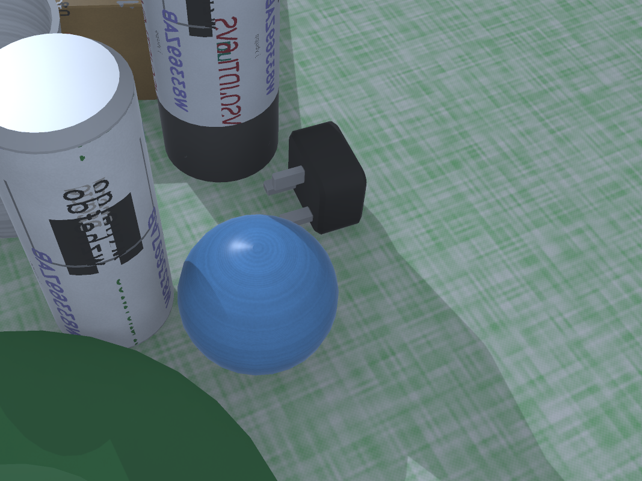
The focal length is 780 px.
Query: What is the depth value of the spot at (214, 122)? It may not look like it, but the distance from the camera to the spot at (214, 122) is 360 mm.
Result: 360 mm
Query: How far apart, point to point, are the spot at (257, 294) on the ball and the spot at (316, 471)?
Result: 78 mm
